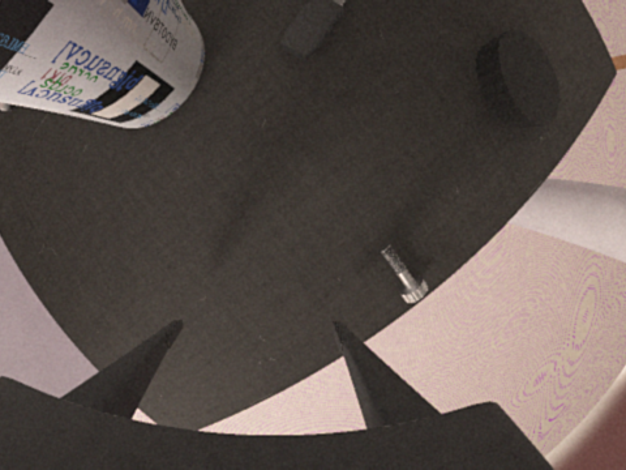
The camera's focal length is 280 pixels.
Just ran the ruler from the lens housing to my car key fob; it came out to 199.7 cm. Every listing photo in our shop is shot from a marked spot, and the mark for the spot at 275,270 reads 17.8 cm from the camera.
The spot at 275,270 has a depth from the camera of 17.8 cm.
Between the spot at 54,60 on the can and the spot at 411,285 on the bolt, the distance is 20.8 cm.
